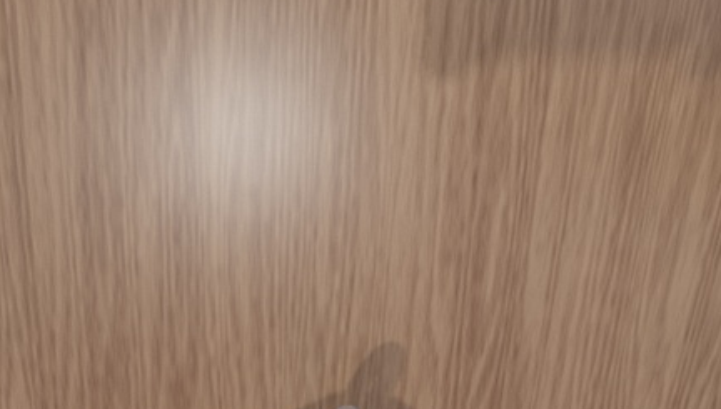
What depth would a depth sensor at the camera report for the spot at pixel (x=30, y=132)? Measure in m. 0.309 metres.
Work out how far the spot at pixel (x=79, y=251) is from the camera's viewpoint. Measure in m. 0.325 metres.
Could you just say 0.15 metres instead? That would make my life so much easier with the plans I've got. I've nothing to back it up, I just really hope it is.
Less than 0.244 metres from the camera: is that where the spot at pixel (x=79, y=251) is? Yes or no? No.
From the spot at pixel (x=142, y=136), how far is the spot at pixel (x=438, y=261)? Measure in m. 0.141 metres.
